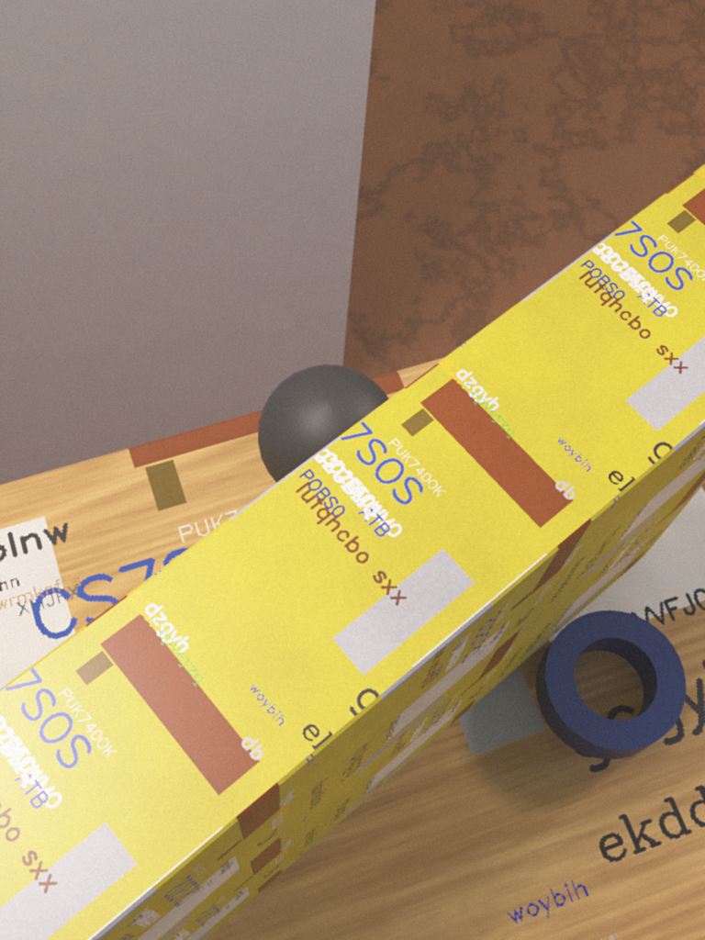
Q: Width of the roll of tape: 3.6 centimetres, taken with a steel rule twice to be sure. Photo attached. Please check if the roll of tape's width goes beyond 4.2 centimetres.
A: no
